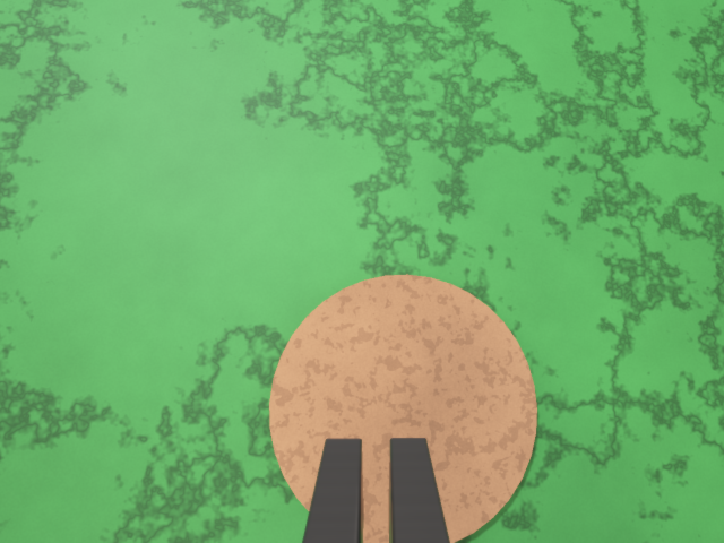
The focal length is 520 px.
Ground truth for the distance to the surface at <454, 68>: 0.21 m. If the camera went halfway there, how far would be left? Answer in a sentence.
Going by the figure you gave, it's 0.105 m.

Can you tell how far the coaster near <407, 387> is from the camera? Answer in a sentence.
The coaster near <407, 387> has a depth from the camera of 0.178 m.

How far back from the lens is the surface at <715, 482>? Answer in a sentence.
Seen from the camera, the surface at <715, 482> lies at a depth of 0.177 m.

